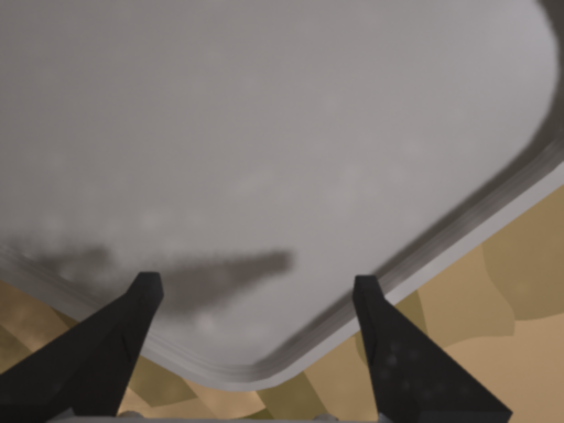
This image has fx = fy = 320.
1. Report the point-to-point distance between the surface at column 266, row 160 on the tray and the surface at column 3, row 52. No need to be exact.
4 in.
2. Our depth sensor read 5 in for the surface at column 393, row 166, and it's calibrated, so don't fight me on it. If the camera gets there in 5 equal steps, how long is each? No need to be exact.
1 in.
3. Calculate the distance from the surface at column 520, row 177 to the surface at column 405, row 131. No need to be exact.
2 in.
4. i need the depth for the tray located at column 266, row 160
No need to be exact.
5 in.
